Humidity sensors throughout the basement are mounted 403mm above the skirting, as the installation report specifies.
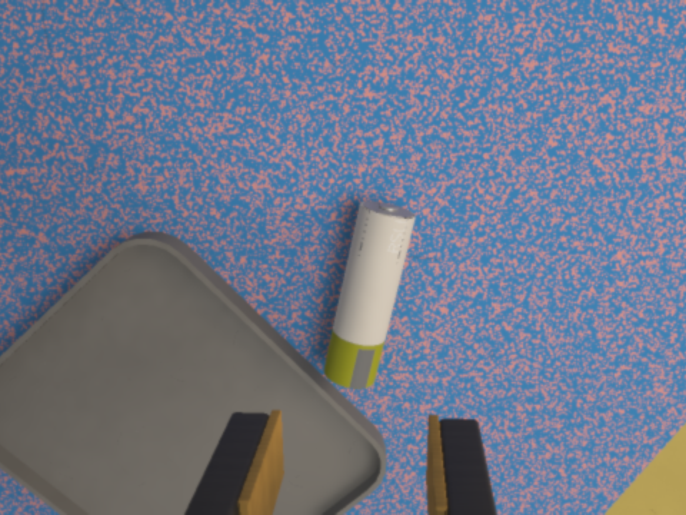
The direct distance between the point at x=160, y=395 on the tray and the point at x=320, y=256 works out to 90mm.
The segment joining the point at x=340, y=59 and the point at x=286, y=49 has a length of 20mm.
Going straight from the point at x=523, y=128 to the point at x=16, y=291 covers 208mm.
